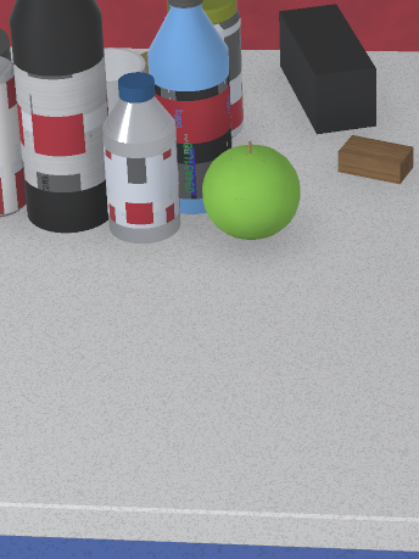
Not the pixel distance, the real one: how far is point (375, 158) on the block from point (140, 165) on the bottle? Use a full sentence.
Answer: The direct distance between point (375, 158) on the block and point (140, 165) on the bottle works out to 0.23 m.
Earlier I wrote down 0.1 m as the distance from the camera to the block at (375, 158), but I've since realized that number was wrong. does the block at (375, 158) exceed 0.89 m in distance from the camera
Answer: Yes
